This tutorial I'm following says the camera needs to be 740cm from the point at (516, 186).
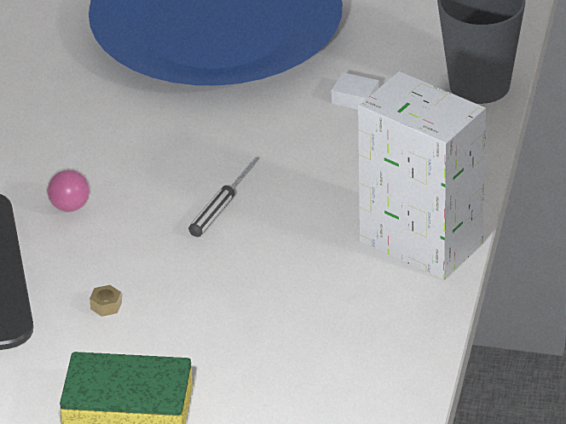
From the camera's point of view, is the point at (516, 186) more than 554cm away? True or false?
False.

